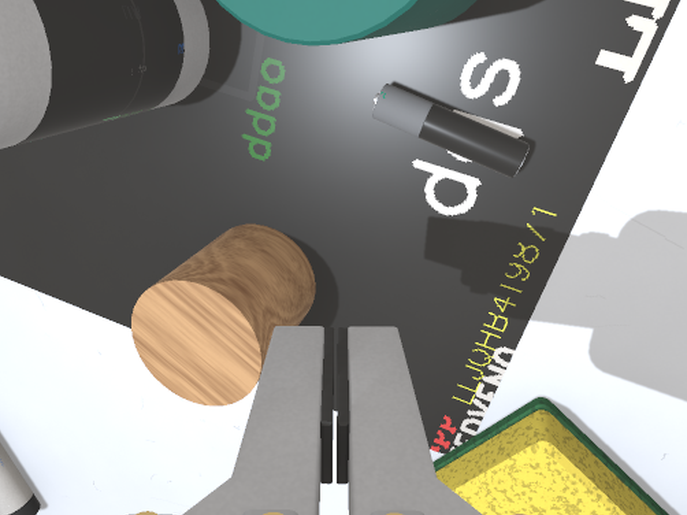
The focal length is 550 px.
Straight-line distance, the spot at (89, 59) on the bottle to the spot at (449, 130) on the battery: 0.092 metres.
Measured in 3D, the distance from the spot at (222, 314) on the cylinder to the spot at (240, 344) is 0.01 metres.
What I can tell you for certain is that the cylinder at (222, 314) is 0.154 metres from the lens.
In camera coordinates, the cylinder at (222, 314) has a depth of 0.154 metres.
